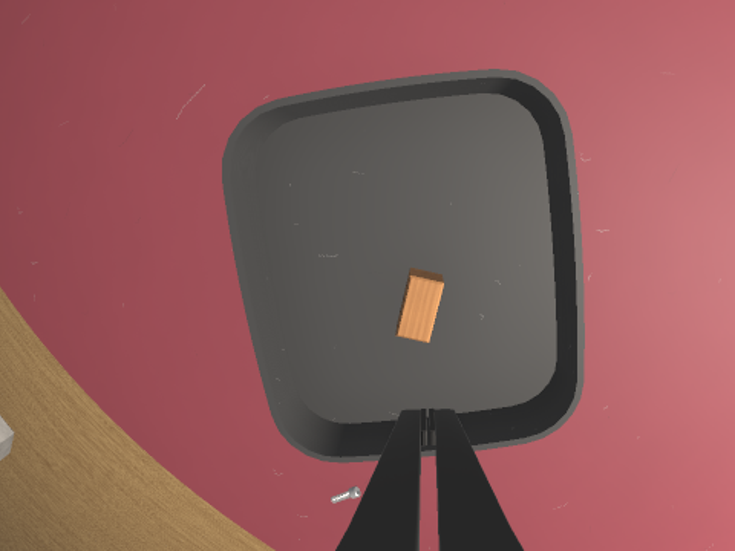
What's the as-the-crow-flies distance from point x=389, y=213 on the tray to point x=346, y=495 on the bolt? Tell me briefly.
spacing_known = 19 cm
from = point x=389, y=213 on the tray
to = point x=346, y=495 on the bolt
19 cm, going by the figure you gave.

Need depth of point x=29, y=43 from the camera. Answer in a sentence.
The camera is 23.5 cm from point x=29, y=43.

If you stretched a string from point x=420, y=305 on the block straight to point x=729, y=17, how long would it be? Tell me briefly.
Straight line: 28.5 cm.

